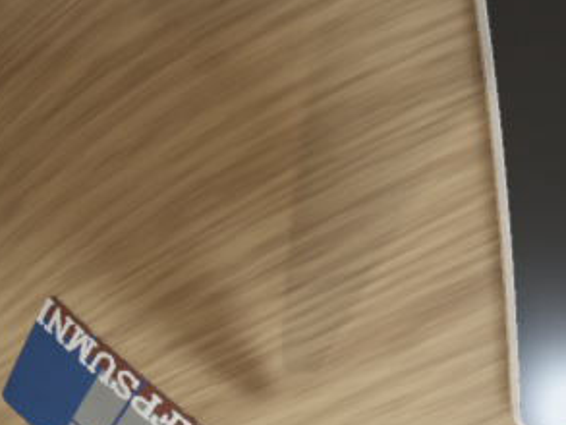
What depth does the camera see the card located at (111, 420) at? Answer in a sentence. The card located at (111, 420) sits 17.4 centimeters from the camera.
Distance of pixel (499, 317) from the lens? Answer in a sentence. Pixel (499, 317) sits 14.2 centimeters from the camera.
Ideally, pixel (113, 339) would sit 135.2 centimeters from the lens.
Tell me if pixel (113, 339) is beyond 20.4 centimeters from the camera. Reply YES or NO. NO
